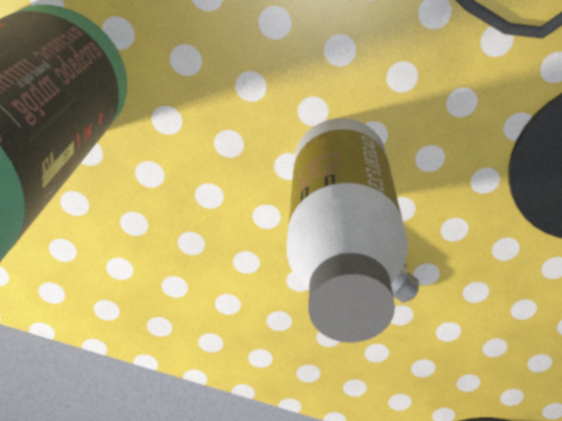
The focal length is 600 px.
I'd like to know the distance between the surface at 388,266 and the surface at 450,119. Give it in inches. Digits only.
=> 4.4
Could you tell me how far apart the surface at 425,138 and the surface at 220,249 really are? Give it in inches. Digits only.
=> 5.1
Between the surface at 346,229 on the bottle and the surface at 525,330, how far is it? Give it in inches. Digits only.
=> 7.9
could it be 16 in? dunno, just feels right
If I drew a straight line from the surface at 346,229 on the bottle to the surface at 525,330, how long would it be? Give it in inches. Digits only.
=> 7.9
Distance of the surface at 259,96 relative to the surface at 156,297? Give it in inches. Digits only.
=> 5.5
